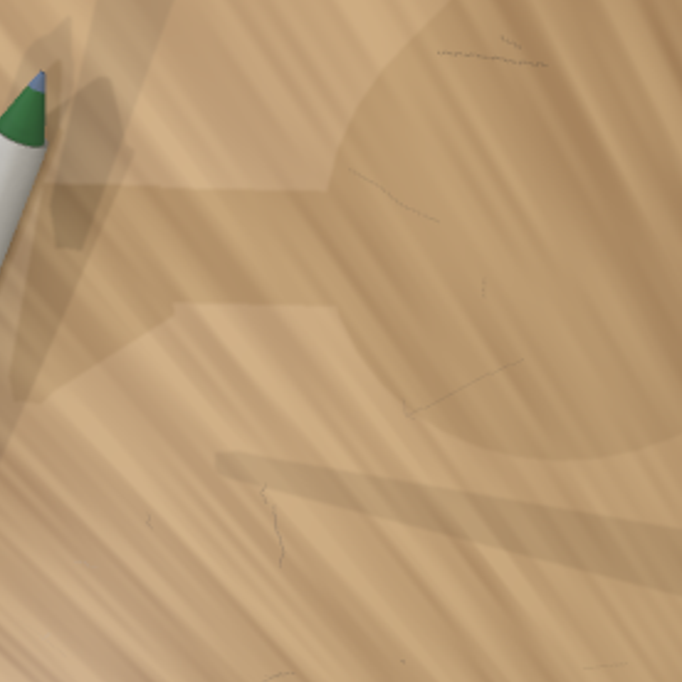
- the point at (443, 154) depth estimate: 5 in.
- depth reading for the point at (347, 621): 6 in.
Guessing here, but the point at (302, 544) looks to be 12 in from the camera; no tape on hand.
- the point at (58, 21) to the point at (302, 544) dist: 4 in.
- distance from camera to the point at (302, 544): 6 in.
